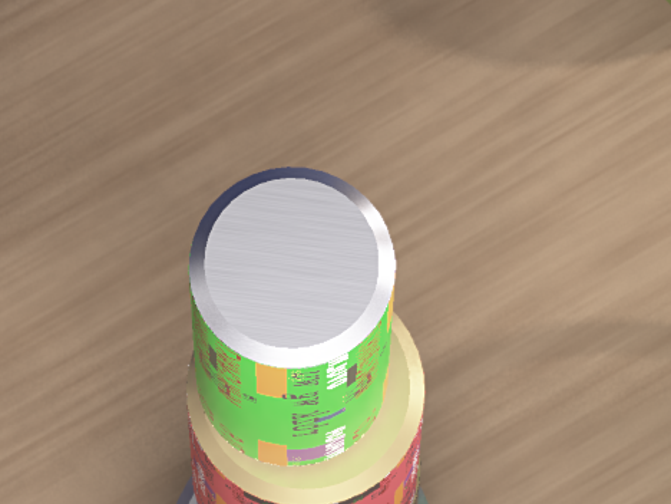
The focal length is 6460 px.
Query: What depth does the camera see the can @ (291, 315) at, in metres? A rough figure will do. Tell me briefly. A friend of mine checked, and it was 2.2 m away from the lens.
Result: From what you told me, 2.2 m.
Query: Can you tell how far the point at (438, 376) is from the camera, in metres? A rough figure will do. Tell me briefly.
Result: The depth is 2.8 m.
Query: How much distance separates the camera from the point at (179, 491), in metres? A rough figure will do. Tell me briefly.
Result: The depth is 2.8 m.
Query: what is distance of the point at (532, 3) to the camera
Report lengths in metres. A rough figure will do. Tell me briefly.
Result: 2.8 m.
